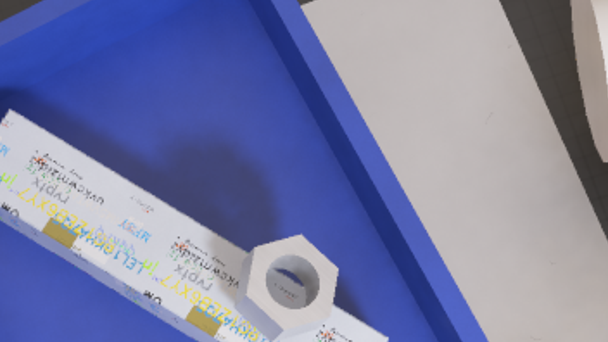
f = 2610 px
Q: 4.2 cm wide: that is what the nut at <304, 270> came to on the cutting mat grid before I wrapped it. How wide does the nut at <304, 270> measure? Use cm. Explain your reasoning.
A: True size = 4.2 cm (your figure)
No estimate is needed, so the answer is 4.2 cm.
